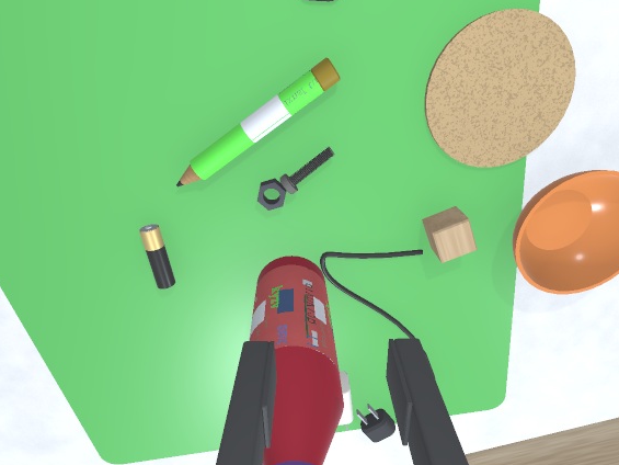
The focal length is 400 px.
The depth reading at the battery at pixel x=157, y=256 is 12 inches.
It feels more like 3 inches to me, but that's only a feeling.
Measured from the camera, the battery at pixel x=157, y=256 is 12 inches away.
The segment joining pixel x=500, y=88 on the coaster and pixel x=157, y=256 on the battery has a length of 11 inches.
